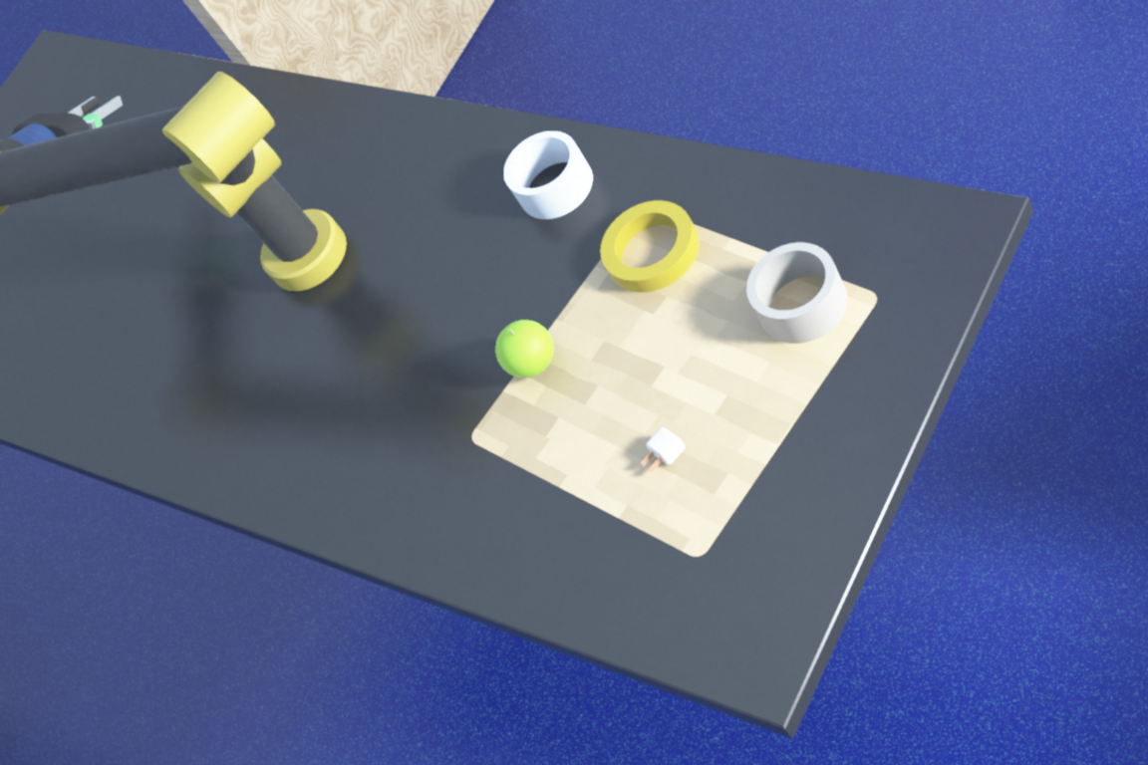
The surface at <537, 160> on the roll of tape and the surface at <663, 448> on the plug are 0.47 metres apart.
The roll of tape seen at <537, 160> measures 0.09 metres across.
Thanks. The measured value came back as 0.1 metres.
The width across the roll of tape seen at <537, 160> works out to 0.1 metres.
